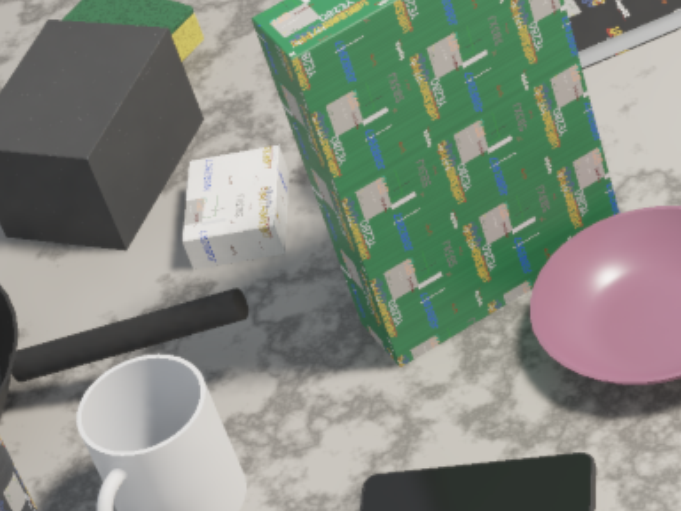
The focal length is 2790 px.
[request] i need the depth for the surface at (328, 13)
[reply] 169 cm.
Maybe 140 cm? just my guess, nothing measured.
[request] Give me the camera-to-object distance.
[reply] 169 cm.
